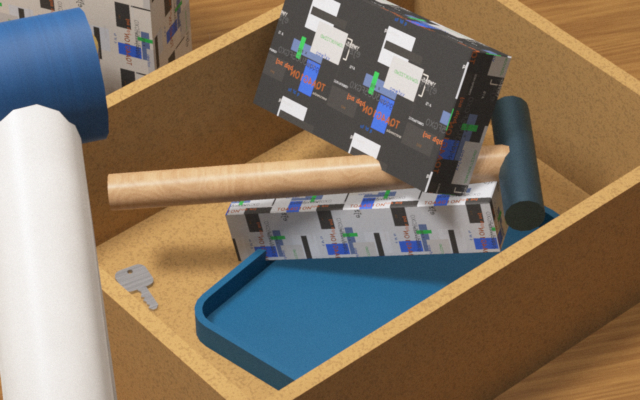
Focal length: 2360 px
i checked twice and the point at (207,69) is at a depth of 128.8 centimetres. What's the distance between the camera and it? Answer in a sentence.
In camera coordinates, the point at (207,69) has a depth of 128.8 centimetres.
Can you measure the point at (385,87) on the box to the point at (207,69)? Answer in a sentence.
The straight-line distance between the point at (385,87) on the box and the point at (207,69) is 11 centimetres.
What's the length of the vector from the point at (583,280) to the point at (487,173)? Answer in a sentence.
The point at (583,280) and the point at (487,173) are 7.5 centimetres apart.
